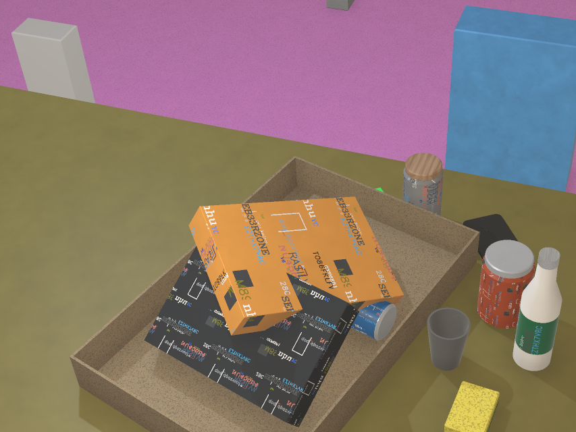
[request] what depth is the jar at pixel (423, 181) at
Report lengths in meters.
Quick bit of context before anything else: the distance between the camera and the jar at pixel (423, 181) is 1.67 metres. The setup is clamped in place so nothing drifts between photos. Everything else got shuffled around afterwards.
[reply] 1.67 metres
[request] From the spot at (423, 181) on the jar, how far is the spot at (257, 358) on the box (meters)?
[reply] about 0.46 metres
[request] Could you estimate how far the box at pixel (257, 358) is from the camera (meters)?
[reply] about 1.45 metres
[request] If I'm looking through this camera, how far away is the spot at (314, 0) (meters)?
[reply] about 4.11 metres
